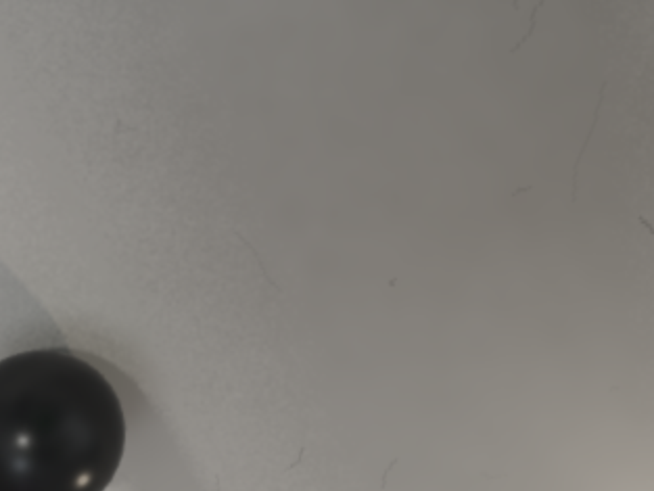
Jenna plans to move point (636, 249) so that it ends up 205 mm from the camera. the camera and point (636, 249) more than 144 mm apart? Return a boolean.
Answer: True
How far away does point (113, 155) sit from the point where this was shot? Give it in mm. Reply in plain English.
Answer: Roughly 170 mm from the viewpoint.
